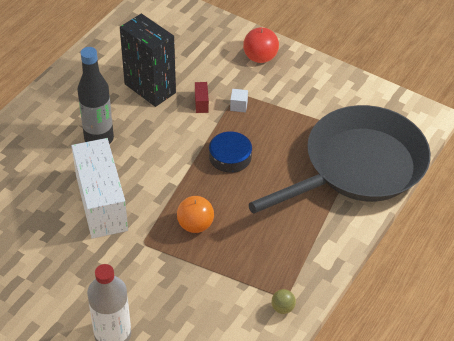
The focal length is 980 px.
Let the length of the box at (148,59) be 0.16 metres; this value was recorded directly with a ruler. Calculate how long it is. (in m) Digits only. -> 0.16
